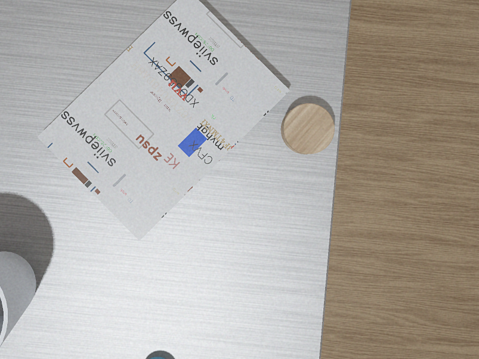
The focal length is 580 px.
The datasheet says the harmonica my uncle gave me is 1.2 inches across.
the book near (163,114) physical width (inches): 4.9
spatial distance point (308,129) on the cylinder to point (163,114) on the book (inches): 4.9
